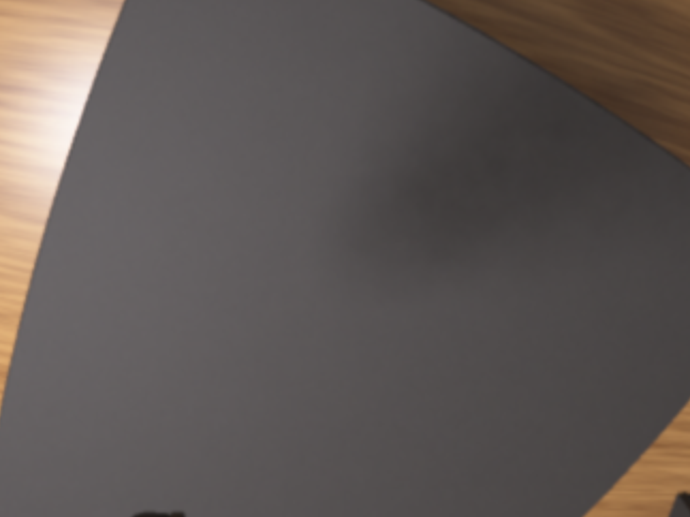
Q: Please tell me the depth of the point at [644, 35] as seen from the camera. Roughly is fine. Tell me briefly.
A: It's roughly 8 in from the lens.
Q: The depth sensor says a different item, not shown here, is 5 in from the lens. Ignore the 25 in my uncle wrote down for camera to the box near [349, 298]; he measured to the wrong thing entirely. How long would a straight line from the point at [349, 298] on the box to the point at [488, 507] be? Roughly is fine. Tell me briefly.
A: ~3 in
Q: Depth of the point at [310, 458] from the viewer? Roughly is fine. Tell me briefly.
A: 7 in.
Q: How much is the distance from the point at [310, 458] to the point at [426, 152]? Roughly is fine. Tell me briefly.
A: roughly 4 in
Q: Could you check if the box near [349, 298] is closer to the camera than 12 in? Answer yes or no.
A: yes
